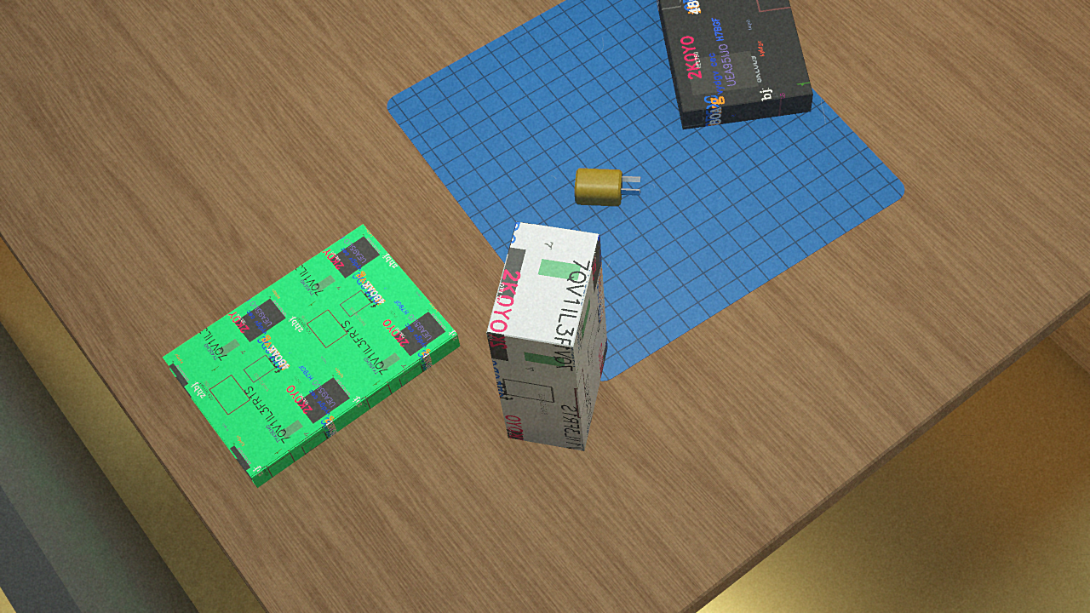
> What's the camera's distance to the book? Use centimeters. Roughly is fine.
approx. 130 cm
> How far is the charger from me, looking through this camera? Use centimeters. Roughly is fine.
approx. 136 cm
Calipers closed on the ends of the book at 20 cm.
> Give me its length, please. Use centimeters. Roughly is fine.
20 cm
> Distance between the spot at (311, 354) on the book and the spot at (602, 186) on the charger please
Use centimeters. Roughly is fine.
approx. 28 cm
